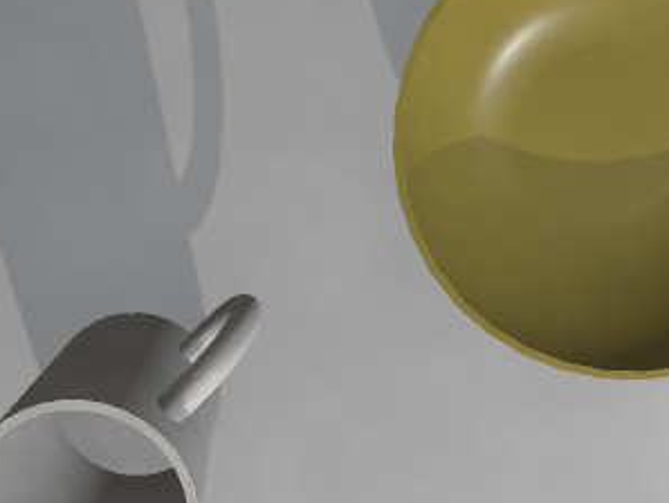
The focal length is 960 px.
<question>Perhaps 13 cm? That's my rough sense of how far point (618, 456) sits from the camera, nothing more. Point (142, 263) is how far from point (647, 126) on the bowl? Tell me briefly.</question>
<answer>approx 19.6 cm</answer>
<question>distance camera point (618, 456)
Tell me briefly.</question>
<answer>The camera is 39.1 cm from point (618, 456).</answer>
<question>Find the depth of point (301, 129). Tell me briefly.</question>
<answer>36.4 cm.</answer>
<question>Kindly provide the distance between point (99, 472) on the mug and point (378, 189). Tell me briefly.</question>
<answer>I get 15.5 cm.</answer>
